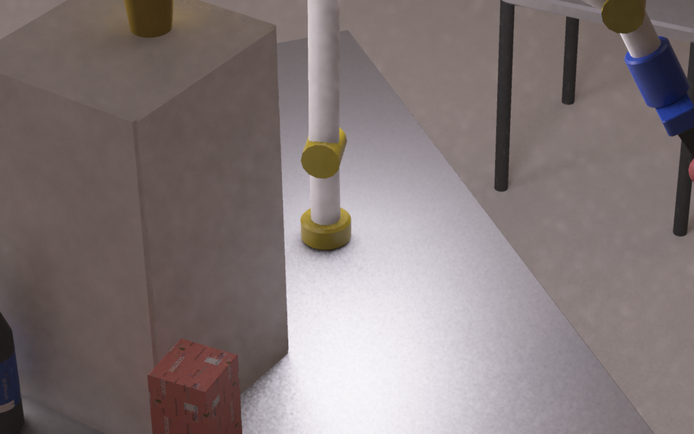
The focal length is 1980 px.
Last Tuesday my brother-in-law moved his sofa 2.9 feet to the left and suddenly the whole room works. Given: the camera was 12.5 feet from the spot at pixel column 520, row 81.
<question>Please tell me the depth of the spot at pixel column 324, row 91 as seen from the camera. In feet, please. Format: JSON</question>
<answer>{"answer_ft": 7.6}</answer>
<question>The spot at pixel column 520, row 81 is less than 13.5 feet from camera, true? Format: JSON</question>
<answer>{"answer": true}</answer>
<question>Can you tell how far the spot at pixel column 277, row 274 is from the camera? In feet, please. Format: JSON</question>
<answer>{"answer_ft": 7.1}</answer>
